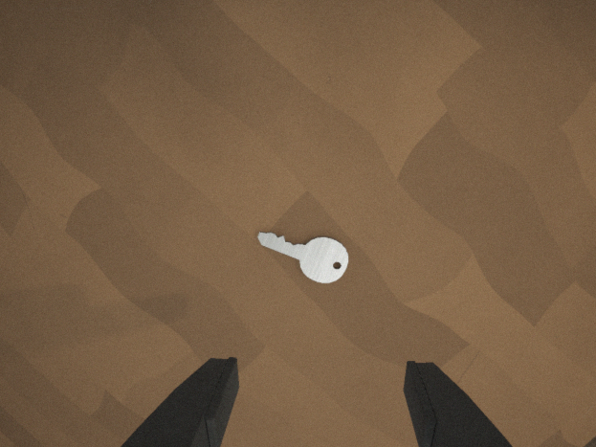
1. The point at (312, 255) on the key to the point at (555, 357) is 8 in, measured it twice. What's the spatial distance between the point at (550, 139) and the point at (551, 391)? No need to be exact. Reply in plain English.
Straight line: 8 in.
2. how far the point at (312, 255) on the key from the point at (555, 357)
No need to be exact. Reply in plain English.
Straight line: 8 in.
